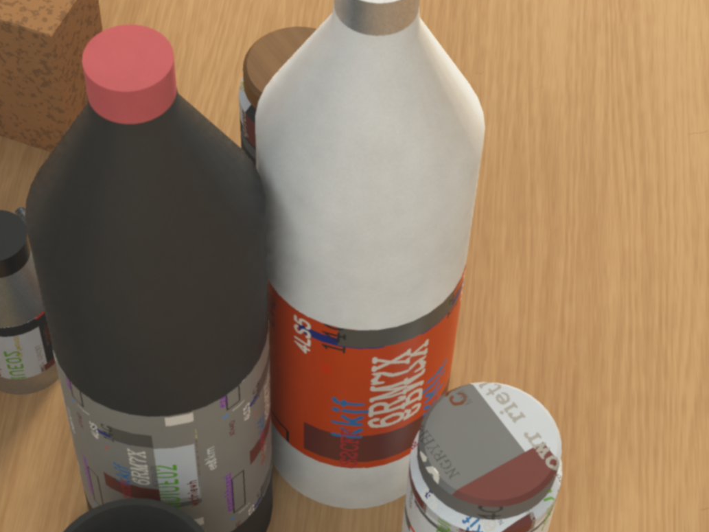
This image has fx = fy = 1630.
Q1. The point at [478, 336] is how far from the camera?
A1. approximately 33.4 in

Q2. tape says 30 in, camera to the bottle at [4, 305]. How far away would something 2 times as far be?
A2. 60 in

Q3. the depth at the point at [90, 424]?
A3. approximately 26 in

